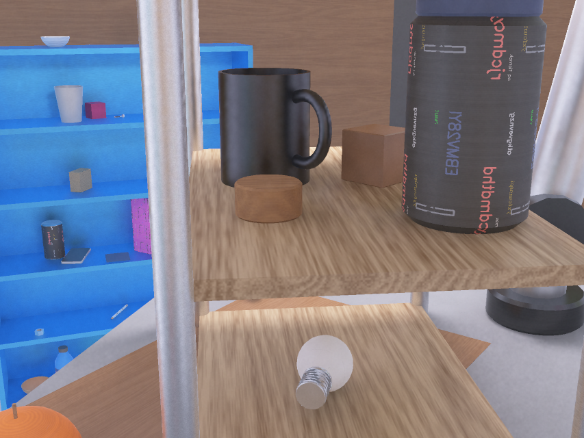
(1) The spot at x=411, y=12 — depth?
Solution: 74 in
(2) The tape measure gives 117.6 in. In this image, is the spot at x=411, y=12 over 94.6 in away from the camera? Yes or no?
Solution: Yes
